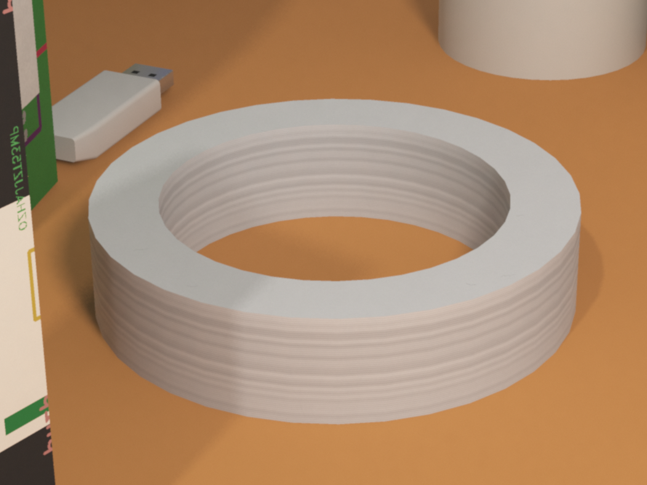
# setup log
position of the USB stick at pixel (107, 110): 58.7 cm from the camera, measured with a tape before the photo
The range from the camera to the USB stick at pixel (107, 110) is 58.7 cm.
